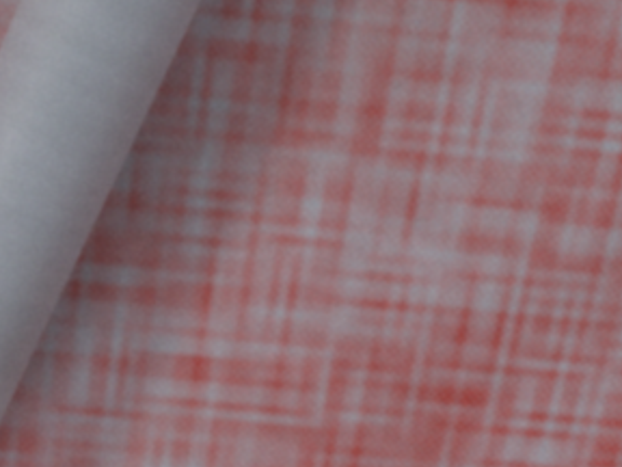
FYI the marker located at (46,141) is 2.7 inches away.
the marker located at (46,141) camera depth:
2.7 inches
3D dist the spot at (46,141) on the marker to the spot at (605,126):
1.9 inches
